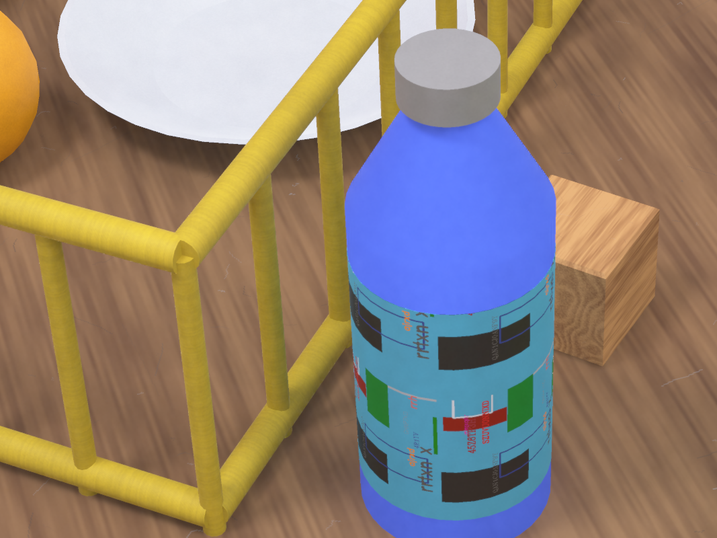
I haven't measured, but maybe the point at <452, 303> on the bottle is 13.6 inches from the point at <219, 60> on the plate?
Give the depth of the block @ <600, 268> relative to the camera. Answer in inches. roughly 30.1 inches
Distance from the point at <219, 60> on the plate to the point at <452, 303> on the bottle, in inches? roughly 12 inches
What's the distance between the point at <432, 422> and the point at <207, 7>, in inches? roughly 12.9 inches
